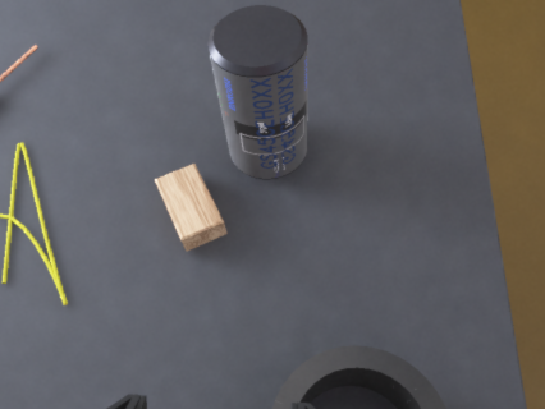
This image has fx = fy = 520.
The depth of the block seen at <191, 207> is 40 cm.
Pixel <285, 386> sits 29.9 cm from the camera.
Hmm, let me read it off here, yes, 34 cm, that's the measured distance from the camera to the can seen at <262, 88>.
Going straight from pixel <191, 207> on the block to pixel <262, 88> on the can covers 11 cm.
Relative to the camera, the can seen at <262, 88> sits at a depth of 34 cm.
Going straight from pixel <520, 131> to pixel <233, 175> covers 106 cm.
